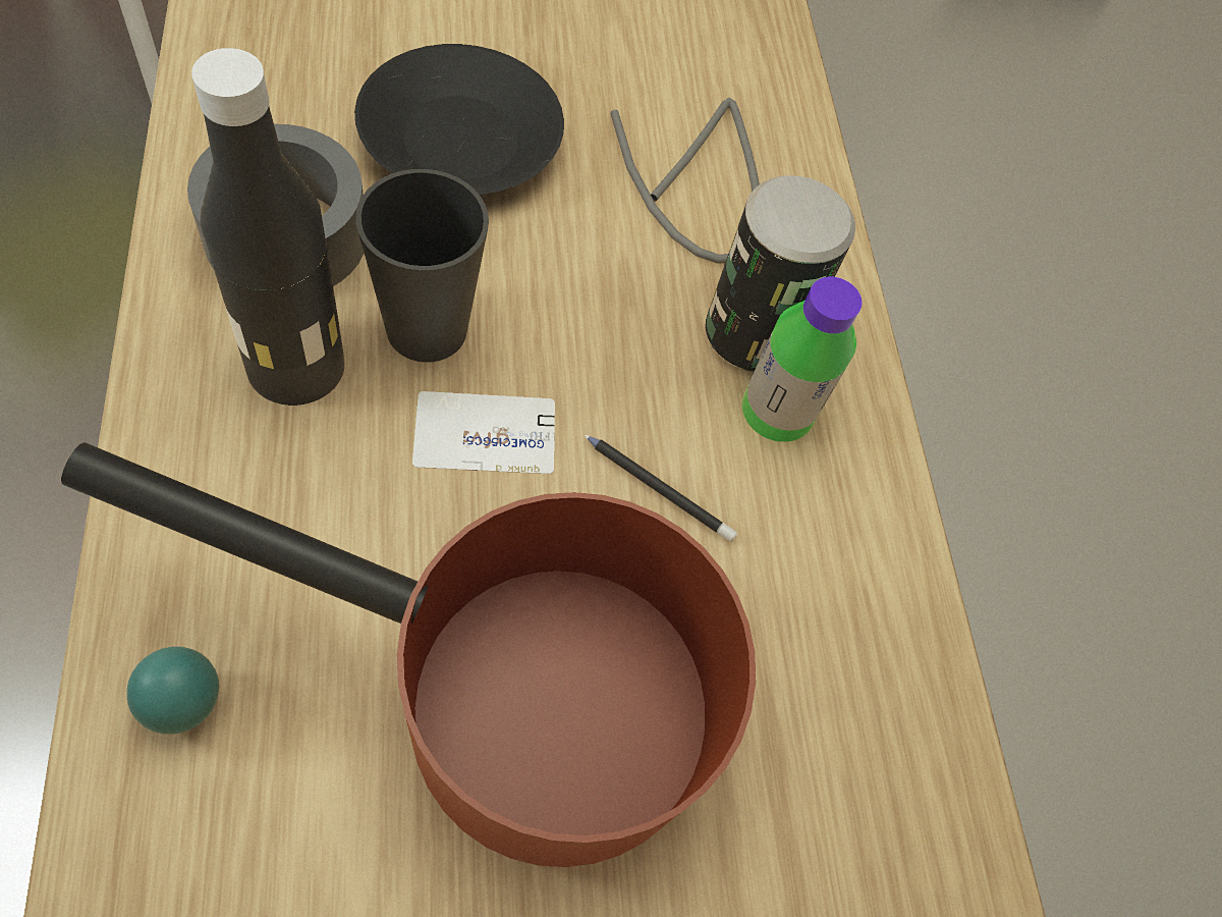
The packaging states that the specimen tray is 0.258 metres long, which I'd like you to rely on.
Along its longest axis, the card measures 0.085 metres.
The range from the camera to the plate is 0.778 metres.
